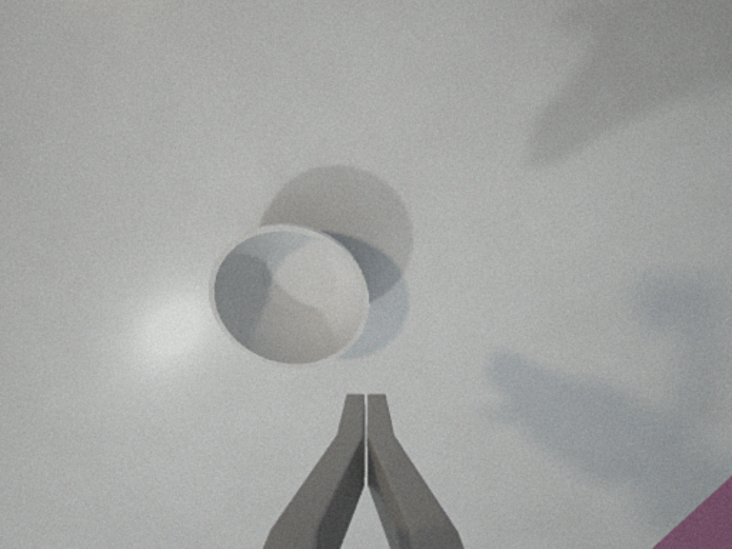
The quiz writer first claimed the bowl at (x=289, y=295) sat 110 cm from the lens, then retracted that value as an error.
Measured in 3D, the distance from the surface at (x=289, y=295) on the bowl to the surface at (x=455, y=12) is 17.5 cm.
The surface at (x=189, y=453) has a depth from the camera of 30.2 cm.
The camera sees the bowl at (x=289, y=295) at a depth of 23.8 cm.
